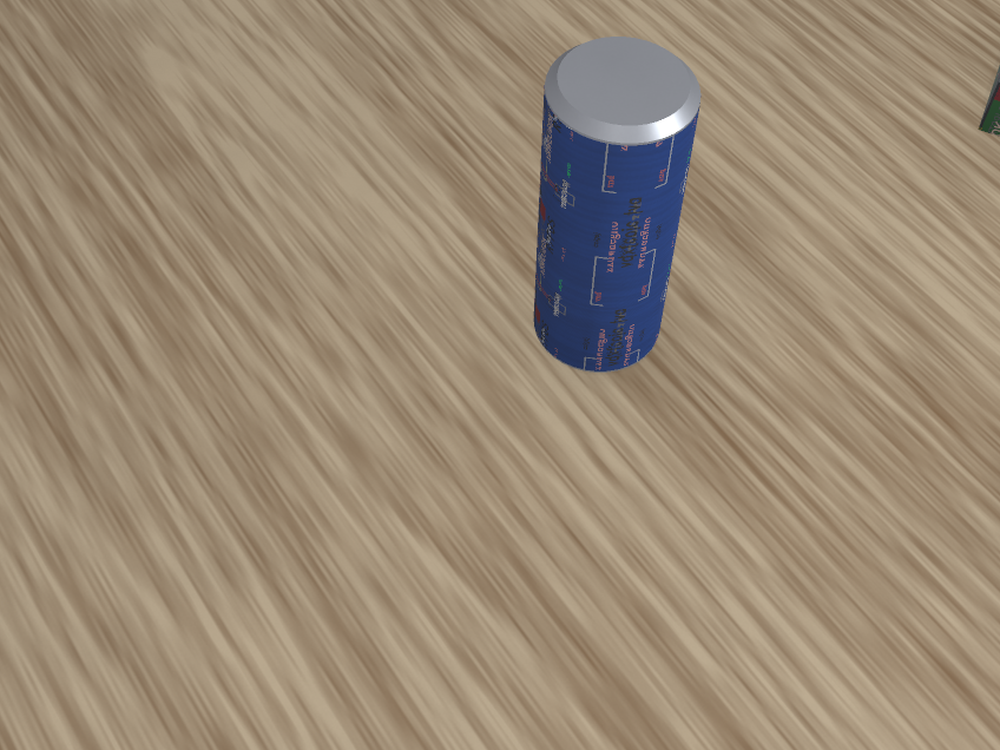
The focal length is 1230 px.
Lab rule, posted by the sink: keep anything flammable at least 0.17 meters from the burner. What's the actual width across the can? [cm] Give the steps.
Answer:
Distance from the camera: about 44.3 cm
Endpoints: (539, 201), (681, 207)
Size in the image = sqrt((681 - 539)^2 + (207 - 201)^2) = 142 px
Physical size = distance from the camera * size in the image / focal length = 44.3 * 142 / 1230 = 5.1 cm
